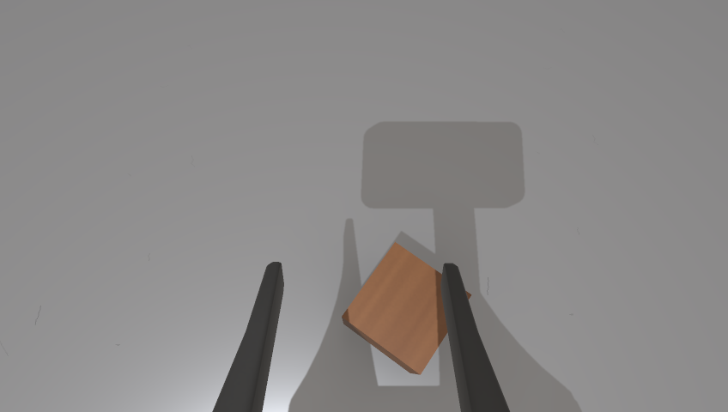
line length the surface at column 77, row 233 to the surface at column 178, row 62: 0.08m.
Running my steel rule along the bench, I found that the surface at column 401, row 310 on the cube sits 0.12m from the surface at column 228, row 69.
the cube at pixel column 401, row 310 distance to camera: 0.14m.
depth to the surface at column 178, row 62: 0.2m.
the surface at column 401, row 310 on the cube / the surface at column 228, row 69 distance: 0.12m.
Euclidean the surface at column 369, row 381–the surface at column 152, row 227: 0.09m.
